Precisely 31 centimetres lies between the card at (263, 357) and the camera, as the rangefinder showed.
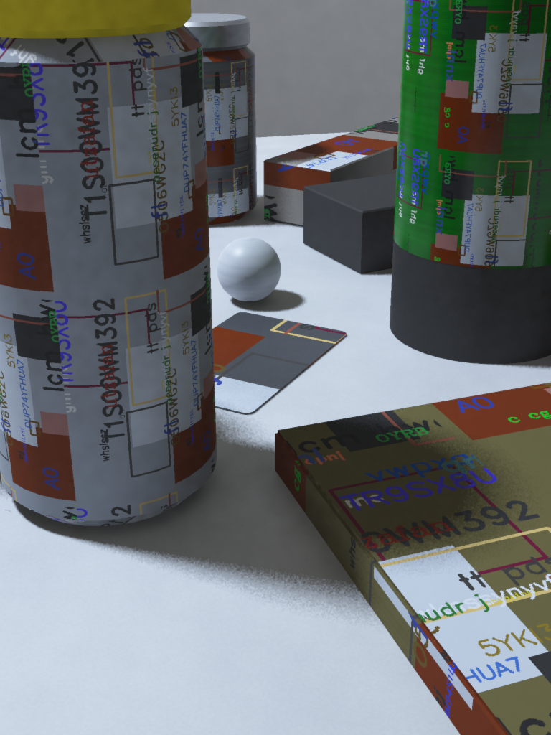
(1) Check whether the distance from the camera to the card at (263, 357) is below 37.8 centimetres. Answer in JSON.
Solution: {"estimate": true}
